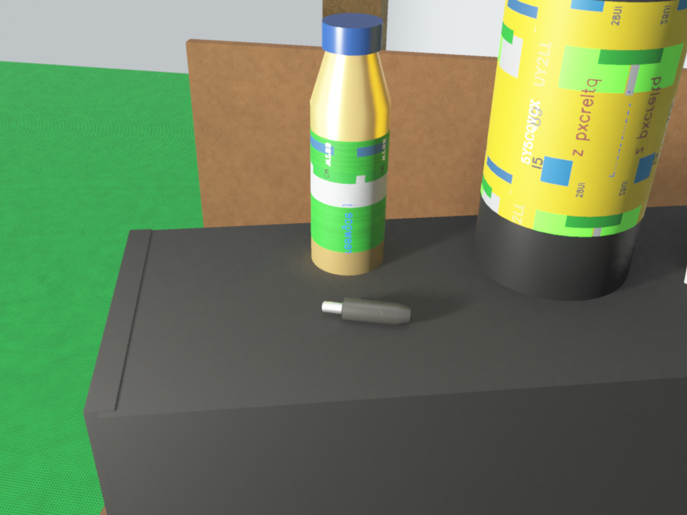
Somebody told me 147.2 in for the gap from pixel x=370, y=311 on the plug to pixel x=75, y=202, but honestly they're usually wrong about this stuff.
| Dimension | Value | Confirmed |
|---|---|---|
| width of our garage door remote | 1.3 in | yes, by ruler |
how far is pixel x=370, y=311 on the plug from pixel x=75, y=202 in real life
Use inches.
about 127.9 in
